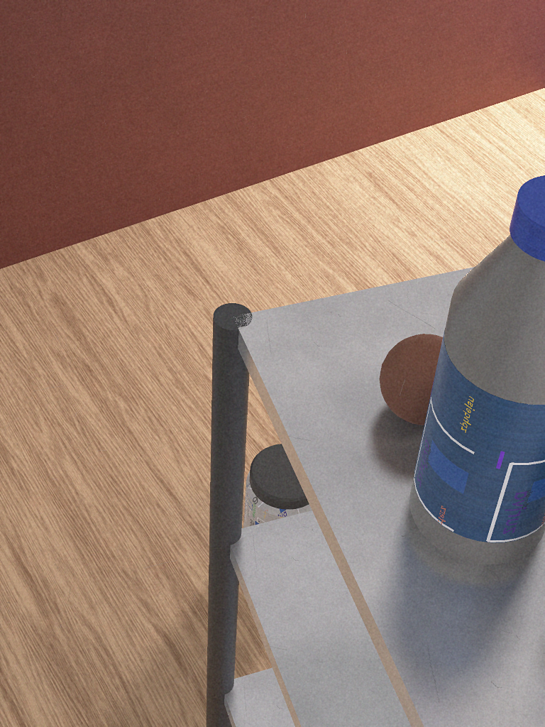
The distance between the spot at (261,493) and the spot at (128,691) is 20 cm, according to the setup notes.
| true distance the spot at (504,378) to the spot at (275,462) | 65 cm |
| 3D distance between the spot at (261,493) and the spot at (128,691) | 20 cm |
